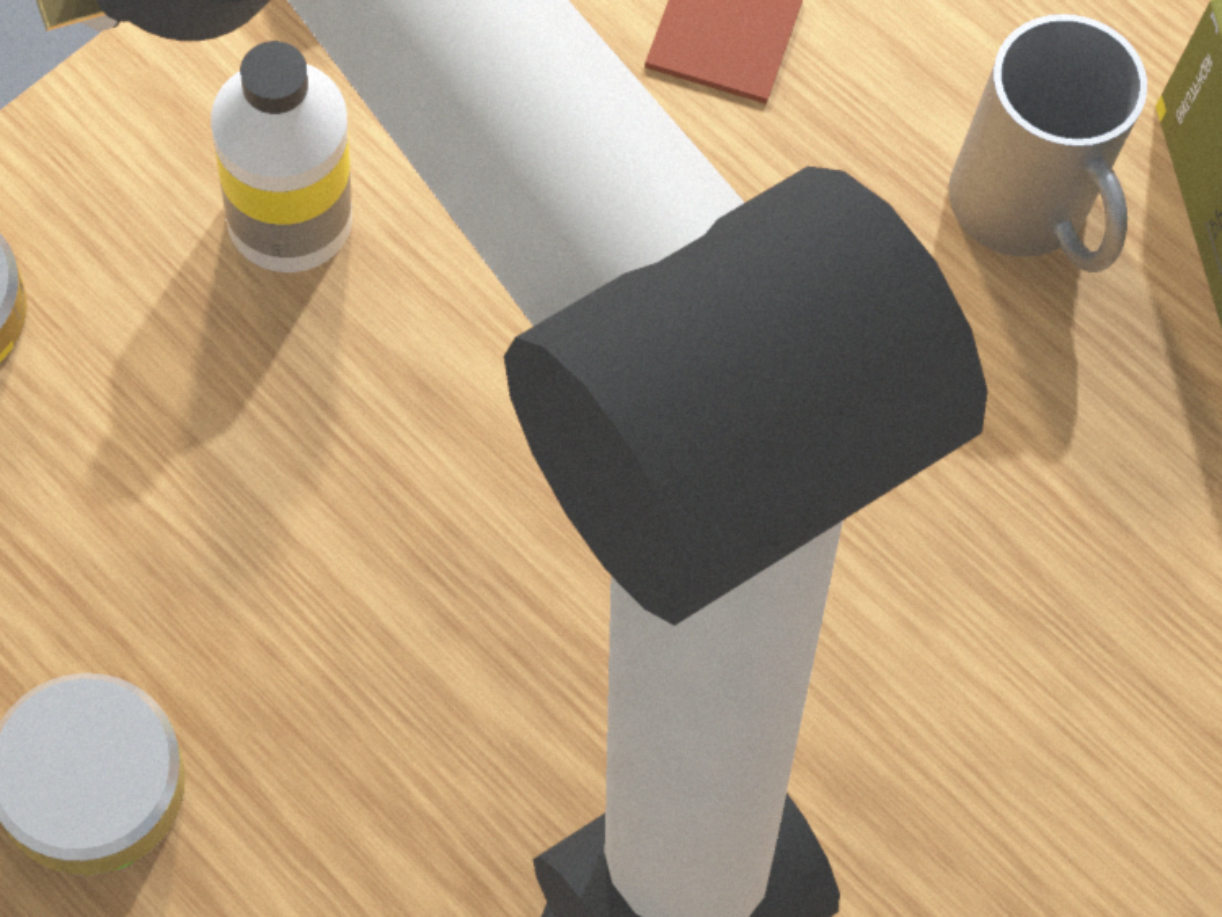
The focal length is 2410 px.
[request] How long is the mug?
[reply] Approx. 11.9 centimeters.
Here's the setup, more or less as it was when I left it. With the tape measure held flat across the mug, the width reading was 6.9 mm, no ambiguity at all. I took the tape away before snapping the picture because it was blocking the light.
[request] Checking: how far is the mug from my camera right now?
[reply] Approx. 111.3 centimeters.
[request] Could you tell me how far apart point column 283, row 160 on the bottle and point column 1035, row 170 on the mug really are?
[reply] Approx. 34.7 centimeters.
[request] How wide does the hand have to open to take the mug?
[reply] It looks closer to 6.9 centimeters, so I'd double-check that 6.9 mm.
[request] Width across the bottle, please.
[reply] Approx. 6.1 centimeters.
